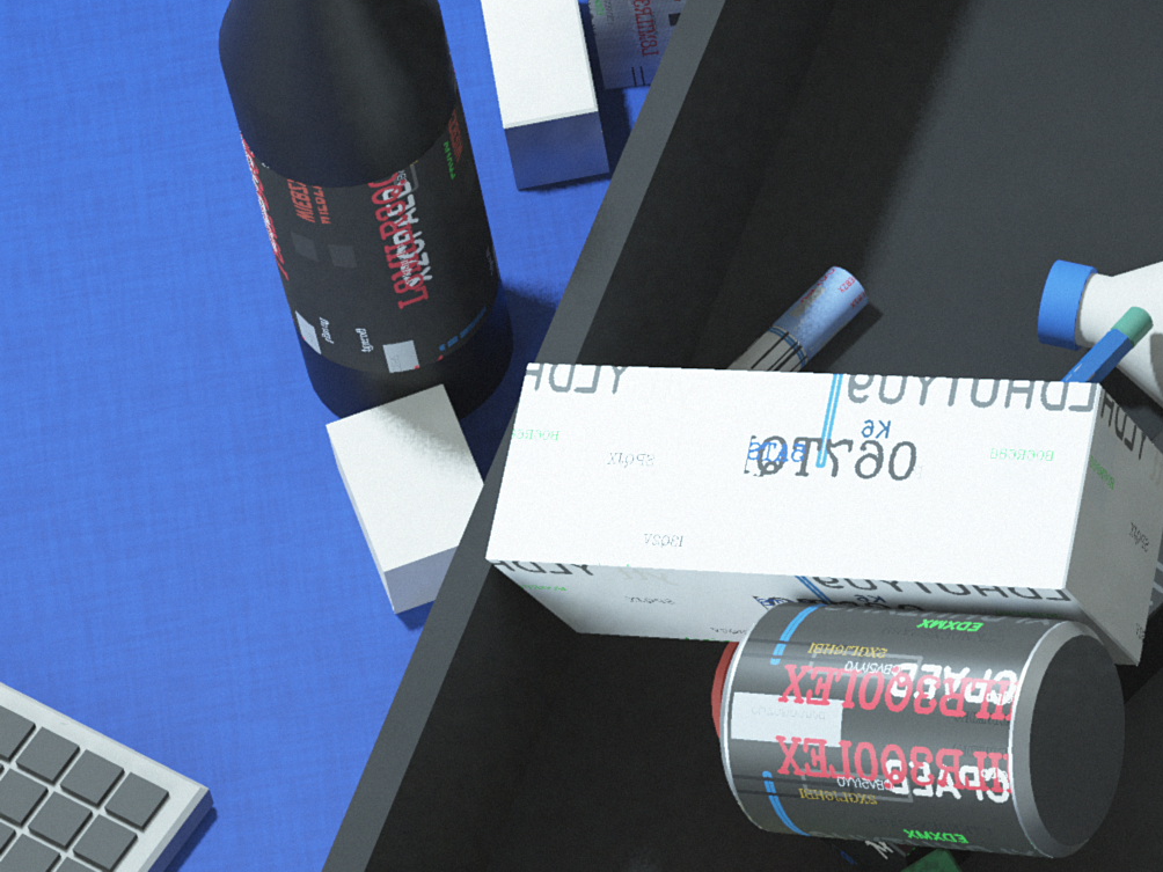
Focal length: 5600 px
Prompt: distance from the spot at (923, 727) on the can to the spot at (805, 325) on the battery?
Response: 0.3m

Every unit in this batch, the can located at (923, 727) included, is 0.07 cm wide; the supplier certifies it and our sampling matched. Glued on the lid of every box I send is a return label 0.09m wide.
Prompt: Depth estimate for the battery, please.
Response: Approximately 2m.

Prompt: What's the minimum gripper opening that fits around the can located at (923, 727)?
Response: I think there's been a mix-up: it looks like 0.07m, not 0.07 cm.

